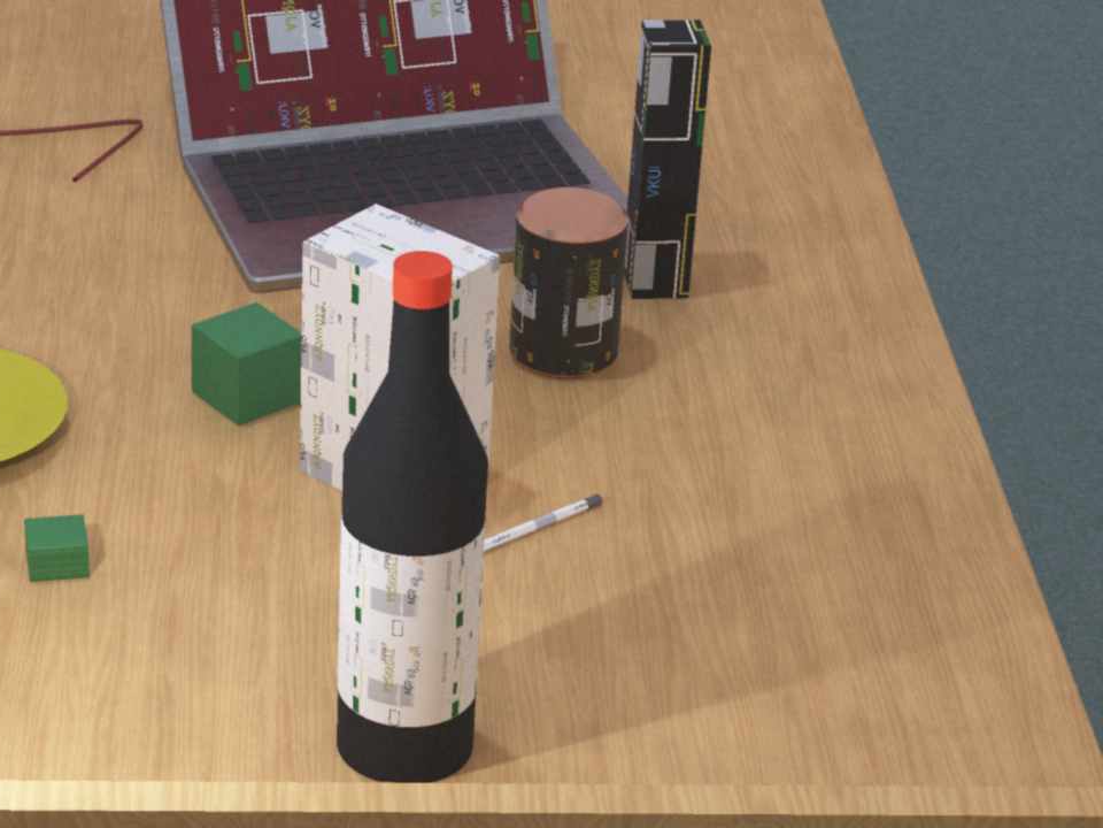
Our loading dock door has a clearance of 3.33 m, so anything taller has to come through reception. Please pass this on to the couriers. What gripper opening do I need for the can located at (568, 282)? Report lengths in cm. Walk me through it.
Distance ≈ 196.7 cm
Opposite edges: (513, 279), (623, 286)
Size in the image = √((623 - 513)² + (286 - 279)²) = 110 px
Focal length ≈ 2970 px
Actual size = distance · size in the image / focal length = 196.7 · 110 / 2970 = 7.3 cm
